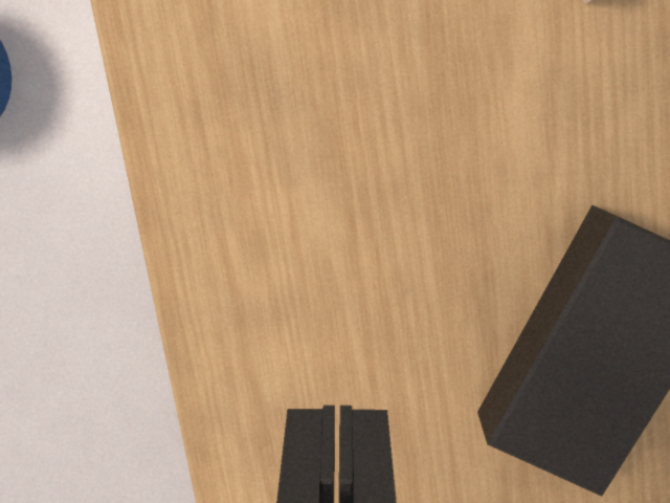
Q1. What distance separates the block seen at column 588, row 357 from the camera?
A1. 22.8 cm

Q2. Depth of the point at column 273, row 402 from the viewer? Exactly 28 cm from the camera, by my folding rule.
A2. 28 cm

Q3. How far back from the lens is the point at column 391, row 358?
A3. 27.1 cm

